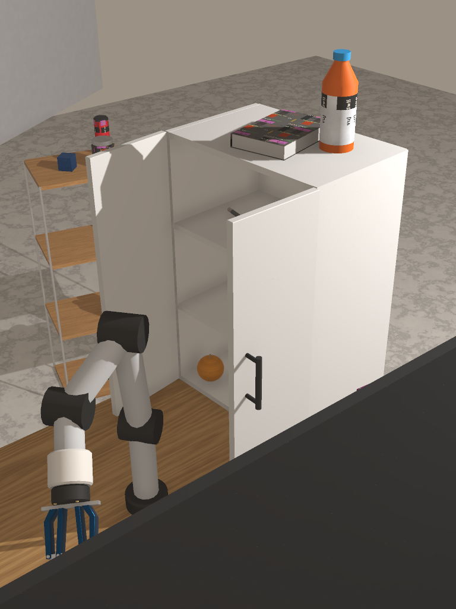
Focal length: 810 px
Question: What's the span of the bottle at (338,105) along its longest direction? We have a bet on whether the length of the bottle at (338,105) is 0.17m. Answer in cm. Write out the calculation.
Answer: Distance from the camera ~ 141.2 cm
Endpoints: (335, 153), (342, 49)
Apparent size = sqrt((342 - 335)**2 + (153 - 49)**2) = 104 px
Real size = distance from the camera * apparent size / focal length = 141.2 * 104 / 810 = 18.1 cm
